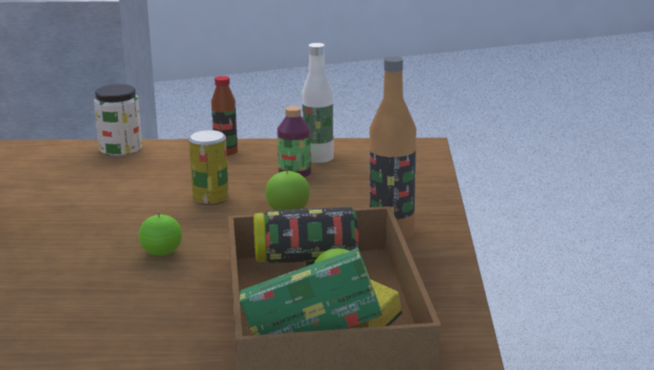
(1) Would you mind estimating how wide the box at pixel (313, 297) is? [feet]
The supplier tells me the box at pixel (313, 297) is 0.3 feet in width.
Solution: 0.3 feet
